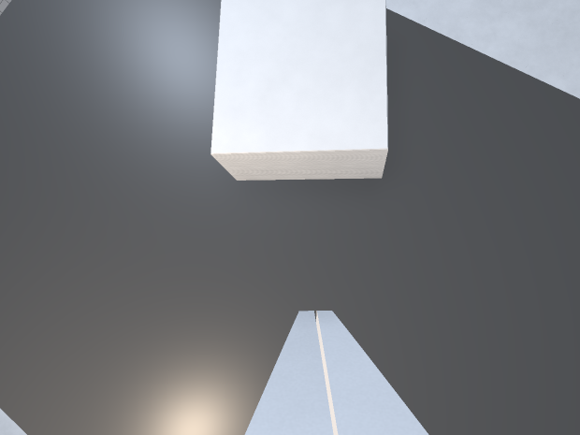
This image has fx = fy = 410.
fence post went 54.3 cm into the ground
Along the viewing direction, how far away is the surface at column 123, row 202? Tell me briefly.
50.3 cm from the camera.
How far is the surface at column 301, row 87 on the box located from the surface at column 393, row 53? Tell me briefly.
roughly 16 cm
